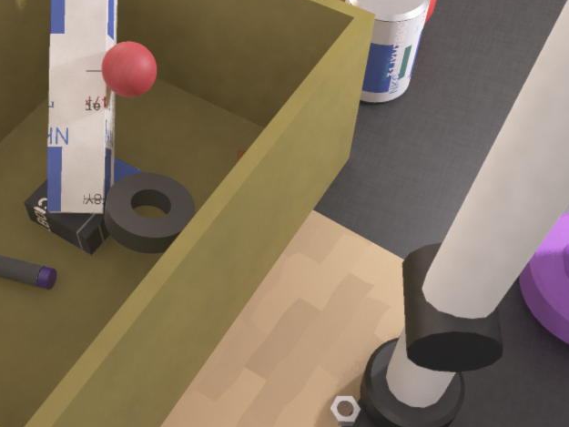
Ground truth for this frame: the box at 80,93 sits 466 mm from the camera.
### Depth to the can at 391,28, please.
532 mm

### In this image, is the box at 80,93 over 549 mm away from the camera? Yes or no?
no

